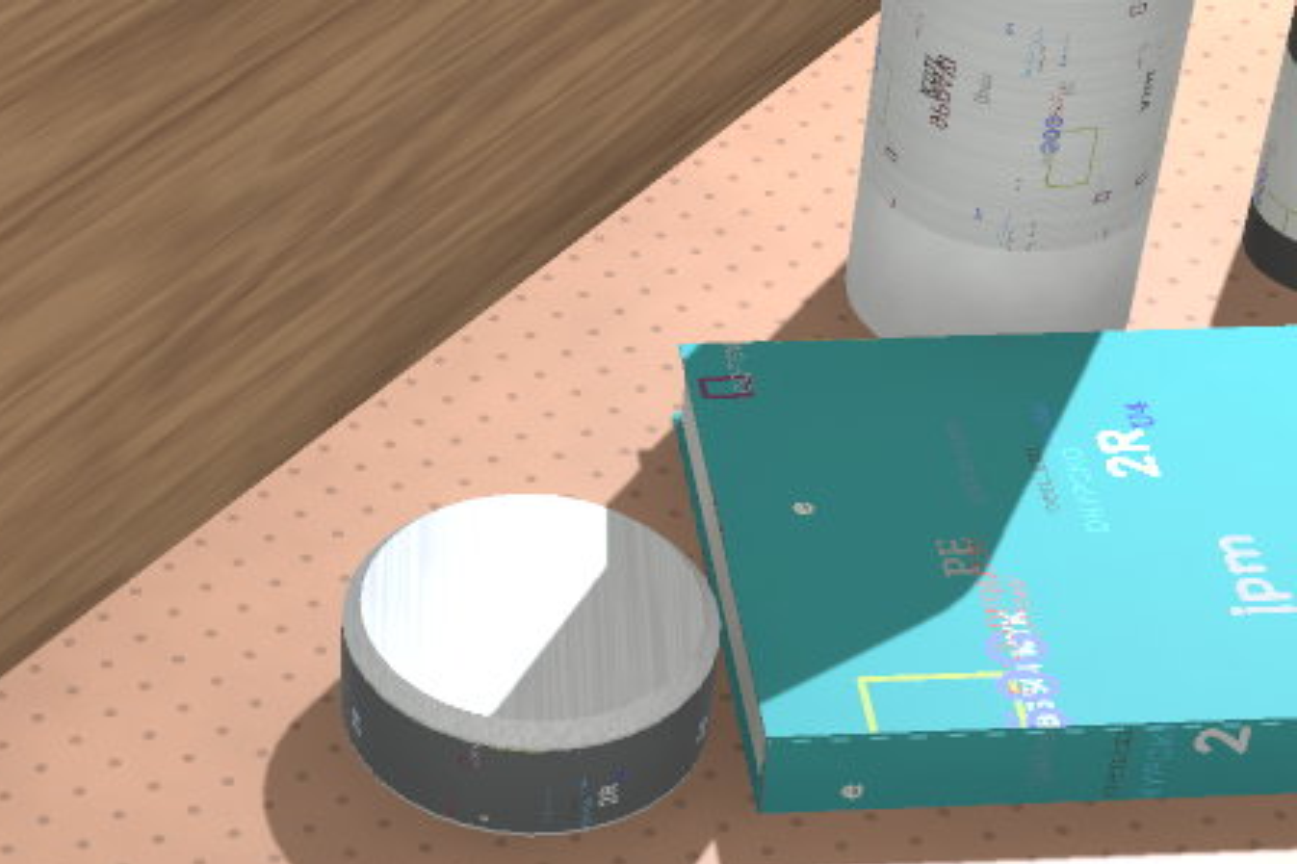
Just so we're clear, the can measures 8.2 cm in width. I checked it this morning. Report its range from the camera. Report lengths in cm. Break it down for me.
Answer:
Physical size = 8.2 cm (as stated)
Endpoints: (342, 664), (714, 664)
Size in pixels = 714 - 342 = 372 px
Focal length ~ 3390 px
Depth = focal length * physical size / size in pixels = 3390 * 8.2 / 372 = 74.7 cm
